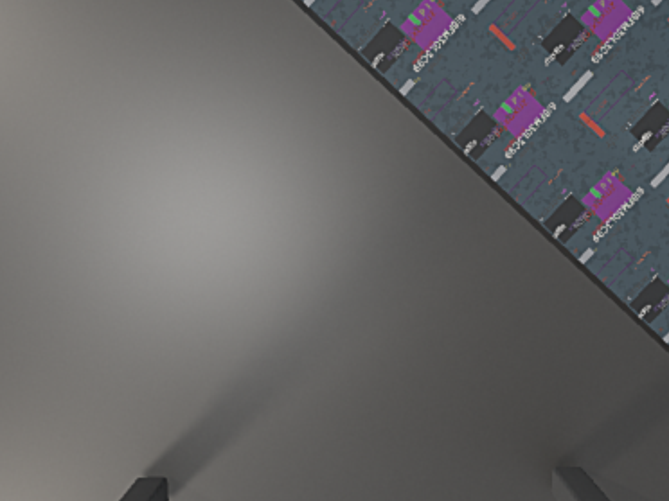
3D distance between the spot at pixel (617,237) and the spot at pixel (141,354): 868mm
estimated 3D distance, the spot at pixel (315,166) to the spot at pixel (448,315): 49mm
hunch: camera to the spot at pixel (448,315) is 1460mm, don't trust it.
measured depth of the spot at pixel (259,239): 140mm
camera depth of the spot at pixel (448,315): 140mm
